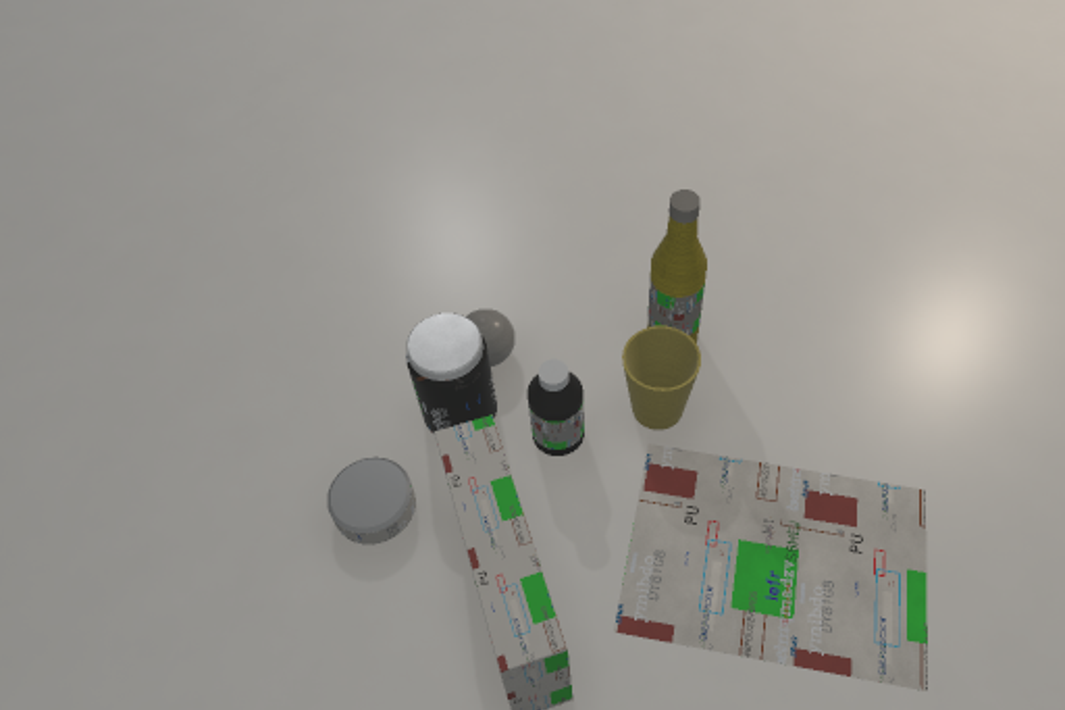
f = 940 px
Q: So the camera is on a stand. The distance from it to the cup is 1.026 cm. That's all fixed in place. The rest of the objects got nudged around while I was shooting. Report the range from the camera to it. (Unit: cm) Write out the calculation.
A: 1.026 cm can't be right, so I'll go by the picture.
Real span ~ 7.6 cm
Endpoints: (627, 378), (695, 378)
Apparent span = 695 - 627 = 68 px
Depth = focal length * real span / apparent span = 940 * 7.6 / 68 = 105.1 cm
